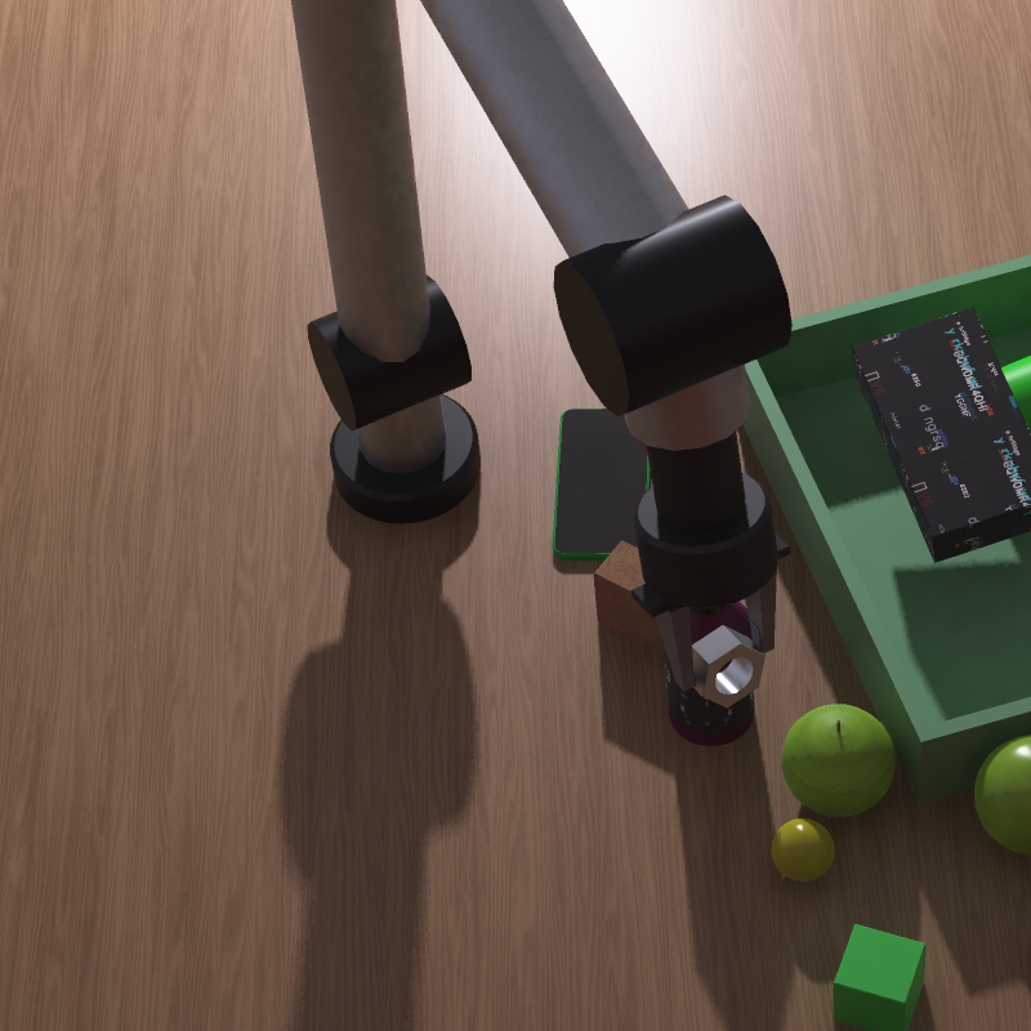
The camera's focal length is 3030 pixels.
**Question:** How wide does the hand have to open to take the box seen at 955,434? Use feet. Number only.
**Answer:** 0.3

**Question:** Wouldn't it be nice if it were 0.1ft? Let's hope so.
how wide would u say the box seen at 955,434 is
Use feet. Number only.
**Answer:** 0.3

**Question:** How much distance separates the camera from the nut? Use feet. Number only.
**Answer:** 5.8

